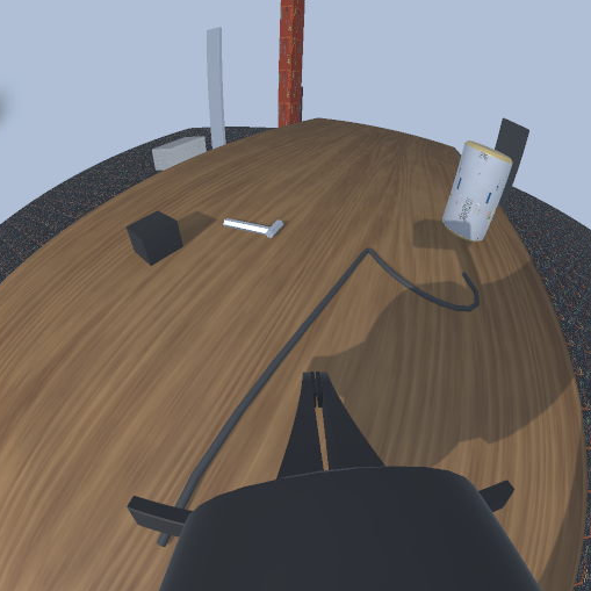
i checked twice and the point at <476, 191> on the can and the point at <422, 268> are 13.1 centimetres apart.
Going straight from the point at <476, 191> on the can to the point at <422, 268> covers 13.1 centimetres.
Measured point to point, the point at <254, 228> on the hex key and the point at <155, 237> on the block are 10.3 centimetres apart.
